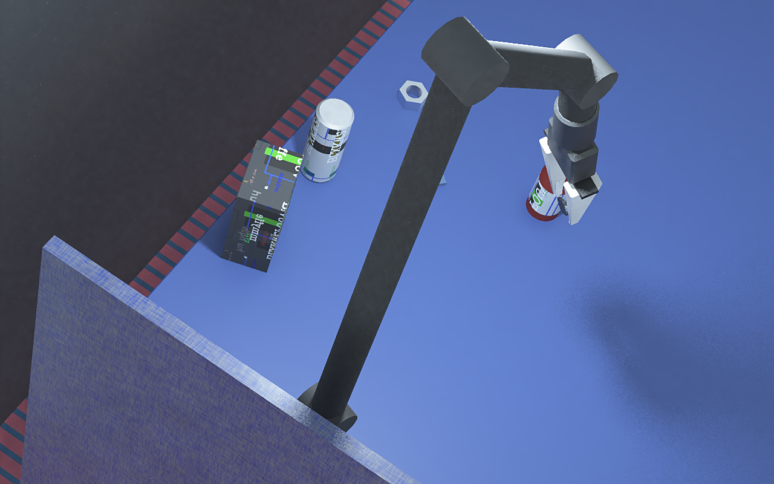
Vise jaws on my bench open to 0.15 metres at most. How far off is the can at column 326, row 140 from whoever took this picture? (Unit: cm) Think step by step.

Physical size ≈ 5.3 cm
Edges: (308, 134), (345, 146)
Size in the image = sqrt((345 - 308)^2 + (146 - 134)^2) = 39 px
Focal length ≈ 1720 px
Distance from the camera = focal length * physical size / size in the image = 1720 * 5.3 / 39 = 233.7 cm
